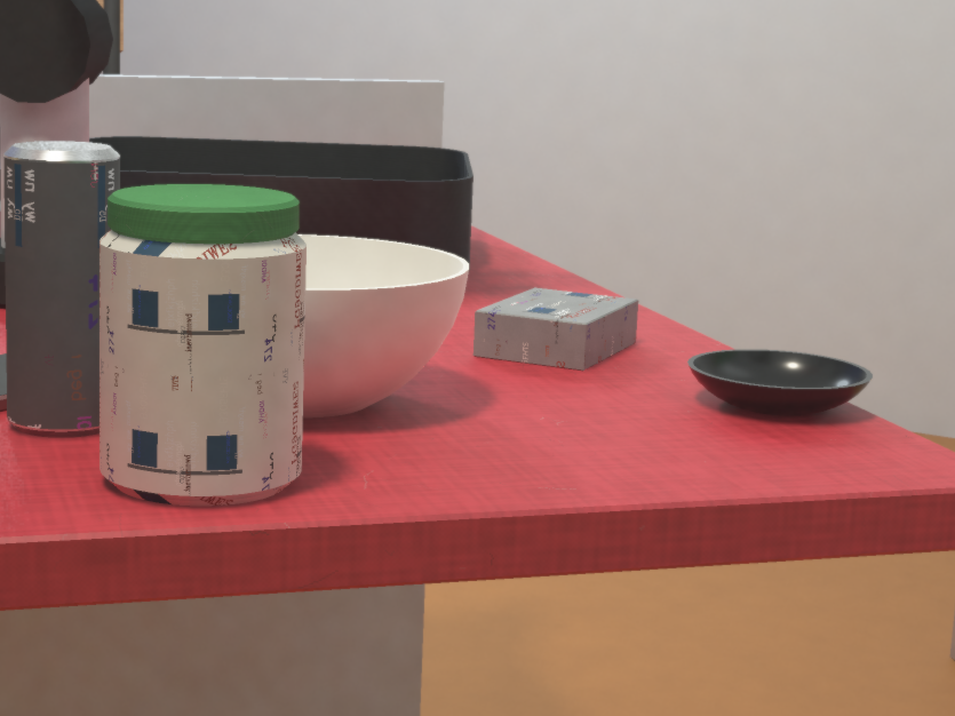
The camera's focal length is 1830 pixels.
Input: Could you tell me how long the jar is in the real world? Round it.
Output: 14 centimetres
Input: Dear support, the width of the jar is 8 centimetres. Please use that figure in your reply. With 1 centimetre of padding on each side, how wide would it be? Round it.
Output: 10 centimetres
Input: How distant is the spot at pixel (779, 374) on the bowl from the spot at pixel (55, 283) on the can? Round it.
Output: 38 centimetres
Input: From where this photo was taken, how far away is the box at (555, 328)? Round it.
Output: 99 centimetres
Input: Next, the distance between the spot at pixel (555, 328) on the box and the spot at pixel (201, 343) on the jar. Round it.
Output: 33 centimetres
